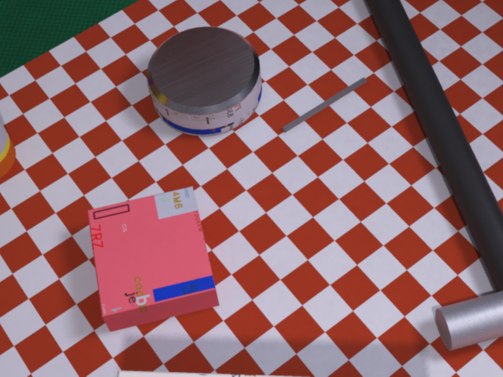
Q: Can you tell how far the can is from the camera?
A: About 24.3 in.
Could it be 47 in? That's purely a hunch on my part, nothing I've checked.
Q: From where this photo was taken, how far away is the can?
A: The depth is 24.3 in.
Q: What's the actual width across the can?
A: I'd put it at 3.3 in.
